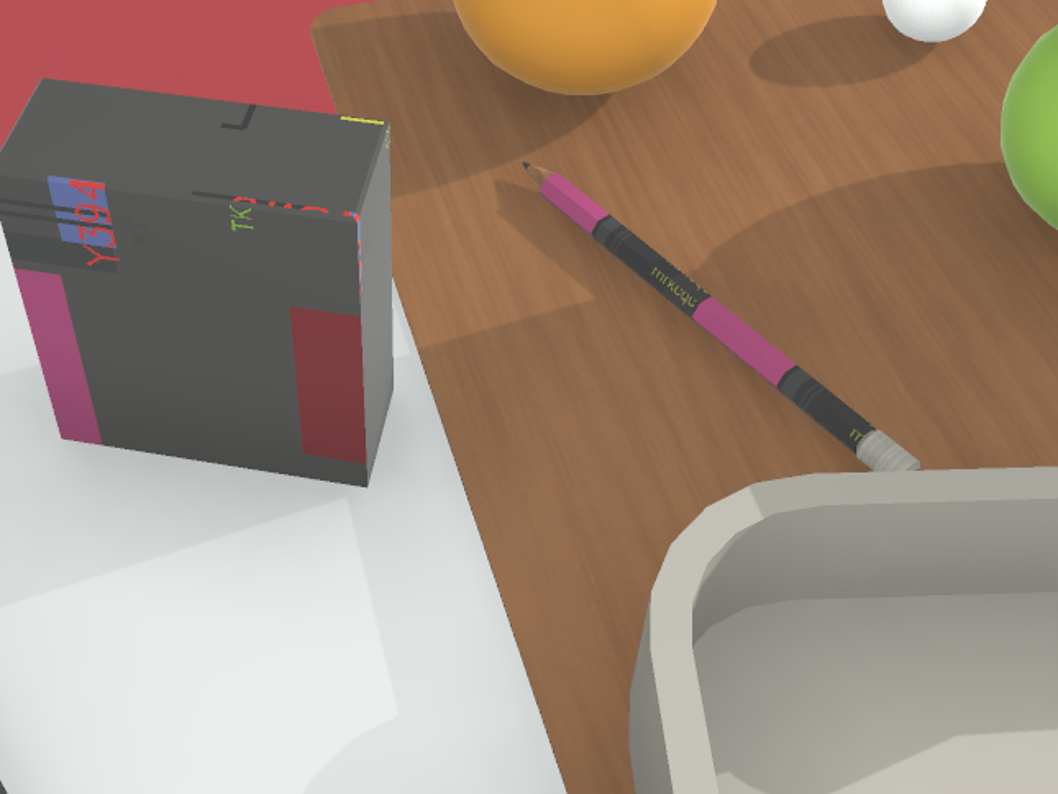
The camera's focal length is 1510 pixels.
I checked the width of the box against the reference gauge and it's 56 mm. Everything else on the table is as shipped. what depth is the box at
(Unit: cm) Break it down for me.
Physical size ≈ 5.6 cm, as given
Opposite edges: (11, 258), (390, 306)
Size in the image = √((390 - 11)² + (306 - 258)²) = 382 px
Distance = focal length · physical size / size in the image = 1510 · 5.6 / 382 = 22.1 cm
